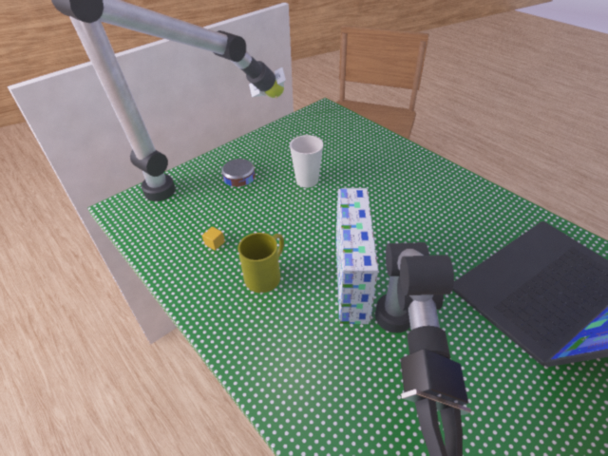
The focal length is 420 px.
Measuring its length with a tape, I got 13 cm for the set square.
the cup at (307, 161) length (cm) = 13
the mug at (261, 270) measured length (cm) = 12
